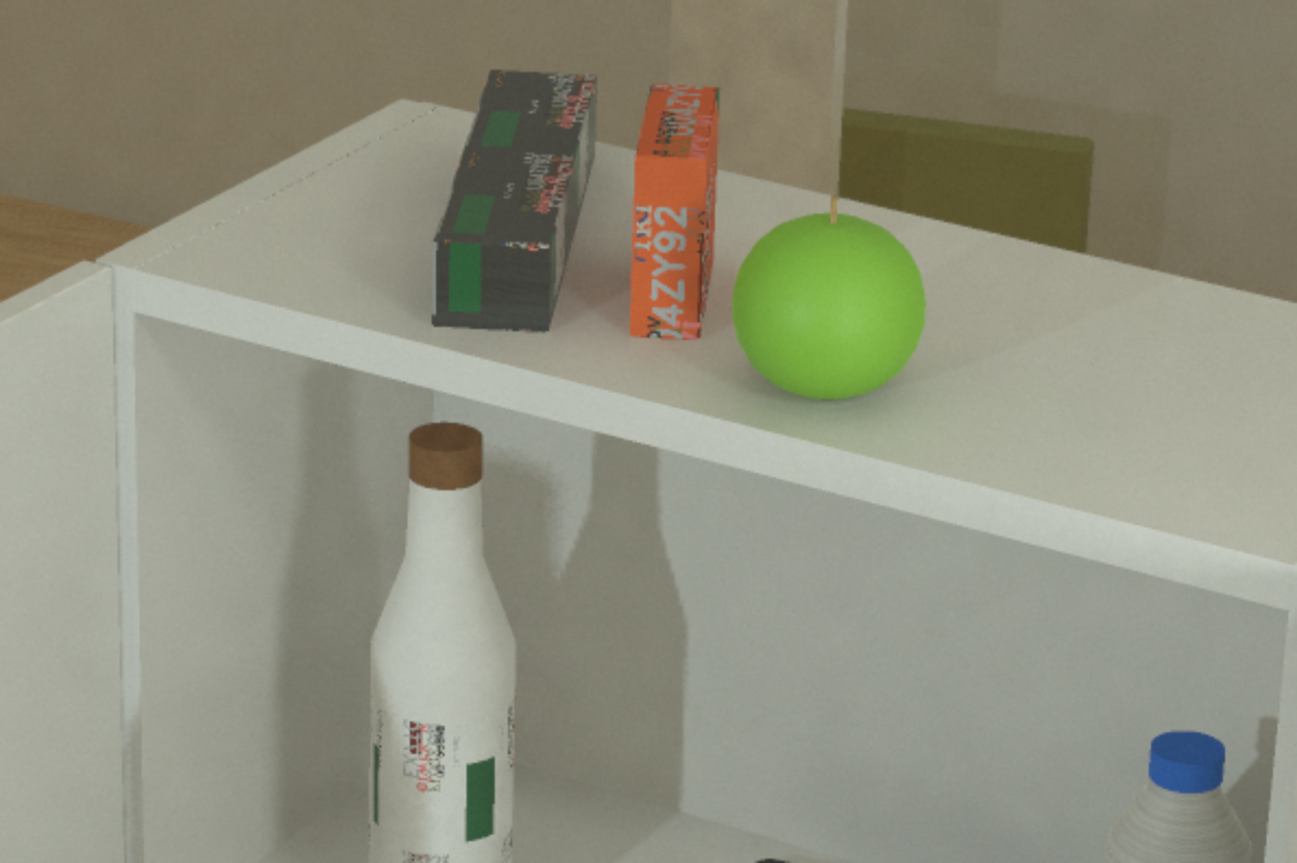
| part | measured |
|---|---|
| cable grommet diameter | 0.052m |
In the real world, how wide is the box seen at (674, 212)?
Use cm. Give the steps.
Depth ≈ 192.5 cm
Opposite edges: (635, 210), (713, 213)
Size in pixels = √((713 − 635)² + (213 − 210)²) = 78 px
Focal length ≈ 5030 px
True size = depth × size in pixels / focal length = 192.5 × 78 / 5030 = 3.0 cm
